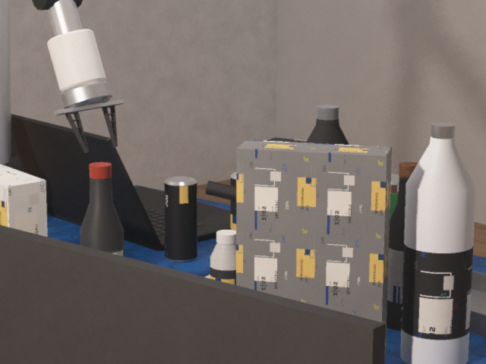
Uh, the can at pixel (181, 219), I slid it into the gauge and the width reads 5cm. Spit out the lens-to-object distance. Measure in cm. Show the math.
True size = 5.0 cm (as stated)
Opposite edges: (165, 219), (197, 219)
Size in the image = 197 - 165 = 32 px
Focal length ≈ 1330 px
Distance from the camera = focal length × true size / size in the image = 1330 × 5.0 / 32 = 207.8 cm
